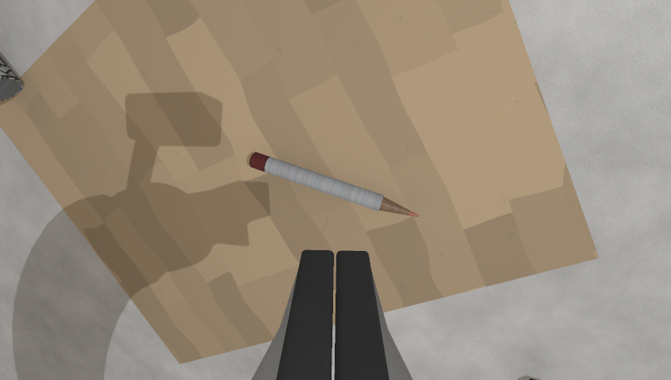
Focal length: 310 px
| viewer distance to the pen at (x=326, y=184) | 19.8 centimeters |
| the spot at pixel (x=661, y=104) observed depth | 15.3 centimeters |
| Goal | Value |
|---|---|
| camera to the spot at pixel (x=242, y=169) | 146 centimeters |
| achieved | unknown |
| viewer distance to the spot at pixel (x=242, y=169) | 22.1 centimeters |
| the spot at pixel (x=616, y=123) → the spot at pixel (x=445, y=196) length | 9.2 centimeters |
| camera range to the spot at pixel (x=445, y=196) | 19.3 centimeters |
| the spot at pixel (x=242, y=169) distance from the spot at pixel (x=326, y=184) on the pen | 6.6 centimeters |
